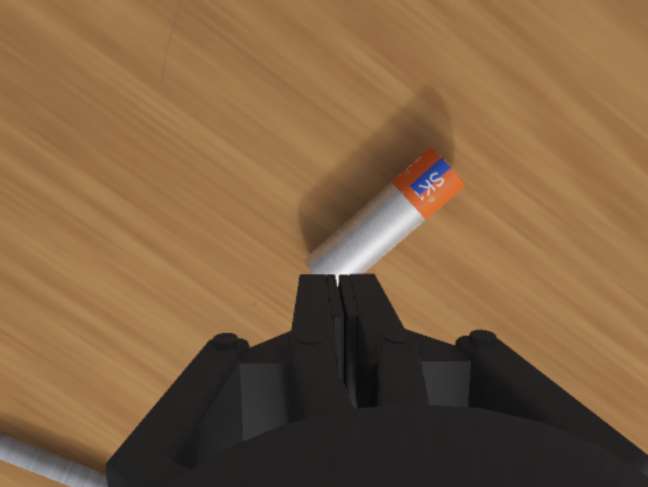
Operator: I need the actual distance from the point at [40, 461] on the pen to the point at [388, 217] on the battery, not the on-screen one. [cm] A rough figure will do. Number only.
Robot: 19
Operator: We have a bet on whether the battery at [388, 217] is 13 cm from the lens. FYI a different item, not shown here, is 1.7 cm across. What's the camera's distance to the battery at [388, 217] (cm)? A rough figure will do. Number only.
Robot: 26
